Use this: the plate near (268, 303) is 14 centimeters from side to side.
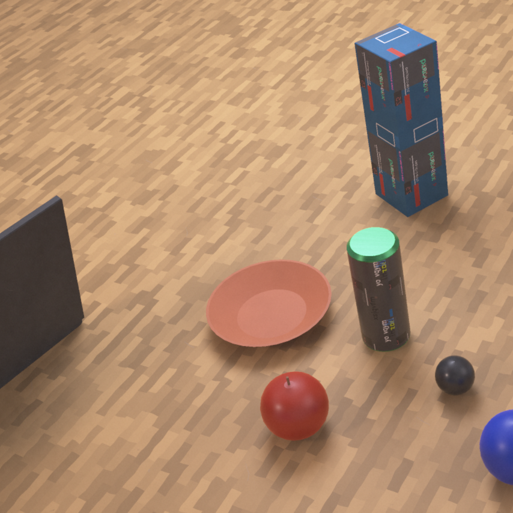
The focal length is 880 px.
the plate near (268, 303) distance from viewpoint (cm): 100.4
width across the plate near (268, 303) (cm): 14
